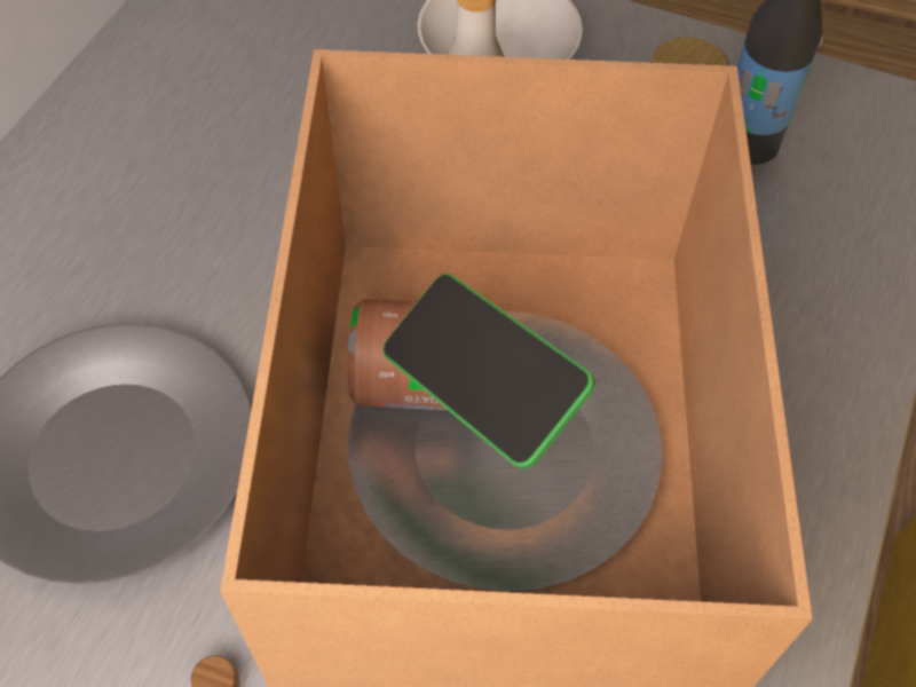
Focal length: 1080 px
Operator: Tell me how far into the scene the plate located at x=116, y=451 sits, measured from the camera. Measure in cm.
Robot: 83.1 centimeters
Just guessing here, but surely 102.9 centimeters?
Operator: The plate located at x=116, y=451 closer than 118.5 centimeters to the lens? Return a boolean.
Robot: true
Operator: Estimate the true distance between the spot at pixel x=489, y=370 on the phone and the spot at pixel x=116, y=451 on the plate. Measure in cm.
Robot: 31.4 centimeters
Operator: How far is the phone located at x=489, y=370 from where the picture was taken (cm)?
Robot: 71.8 centimeters
